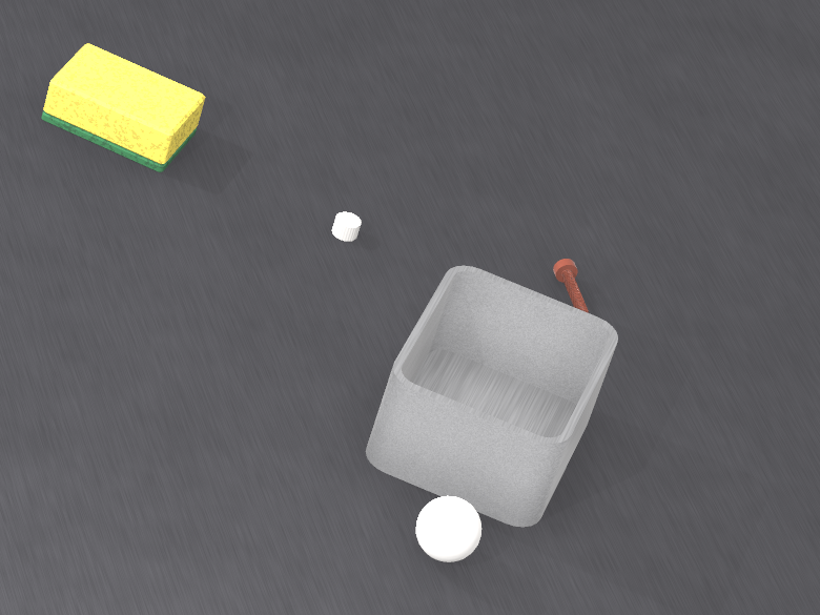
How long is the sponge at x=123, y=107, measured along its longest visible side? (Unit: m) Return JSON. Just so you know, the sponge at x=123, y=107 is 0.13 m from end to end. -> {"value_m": 0.13}
